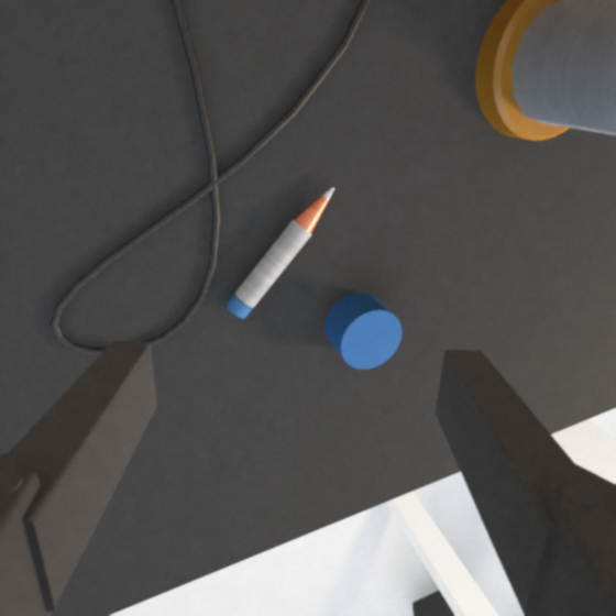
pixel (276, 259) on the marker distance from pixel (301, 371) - 0.1 meters
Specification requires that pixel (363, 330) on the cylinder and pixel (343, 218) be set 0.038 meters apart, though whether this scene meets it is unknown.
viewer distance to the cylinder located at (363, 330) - 0.32 meters
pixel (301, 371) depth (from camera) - 0.354 meters
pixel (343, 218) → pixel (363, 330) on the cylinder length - 0.075 meters
